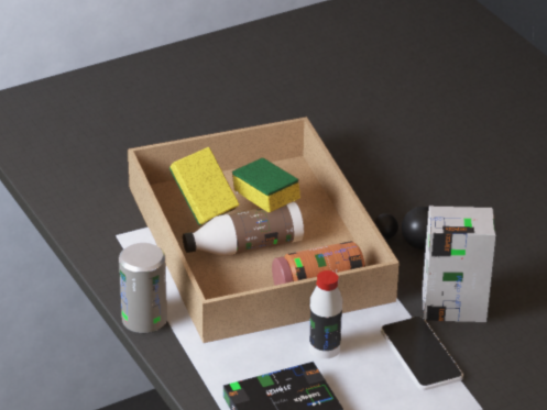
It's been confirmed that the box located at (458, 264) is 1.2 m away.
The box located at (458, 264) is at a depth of 1.2 m.
